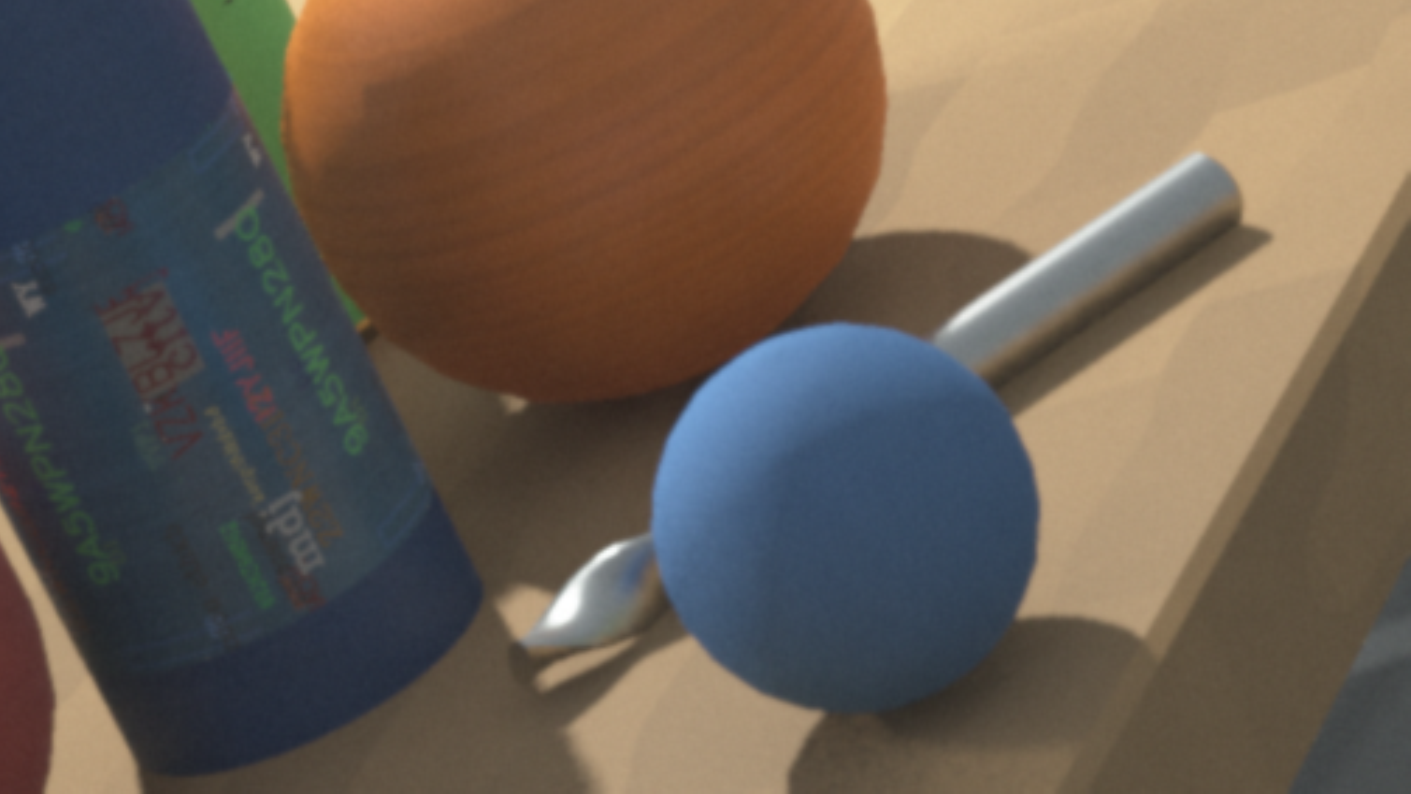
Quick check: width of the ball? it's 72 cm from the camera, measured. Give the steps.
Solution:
Distance from the camera = 72.0 cm (from the question)
Endpoints: (655, 519), (1039, 519)
Span in the image = 1039 - 655 = 384 px
Focal length ~ 6560 px
Real span = distance from the camera * span in the image / focal length = 72.0 * 384 / 6560 = 4.2 cm
